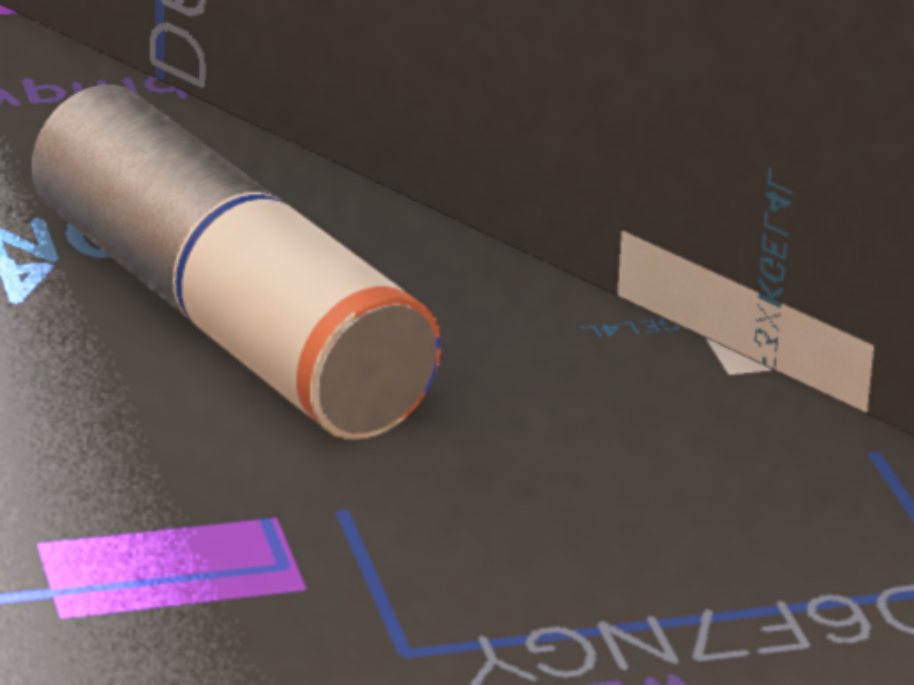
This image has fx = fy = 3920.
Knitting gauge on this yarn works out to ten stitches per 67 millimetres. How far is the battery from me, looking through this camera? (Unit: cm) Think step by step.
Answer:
Real span ≈ 1.8 cm
Endpoints: (190, 318), (279, 200)
Apparent span = sqrt((279 - 190)^2 + (318 - 200)^2) = 148 px
Depth = focal length * real span / apparent span = 3920 * 1.8 / 148 = 47.7 cm
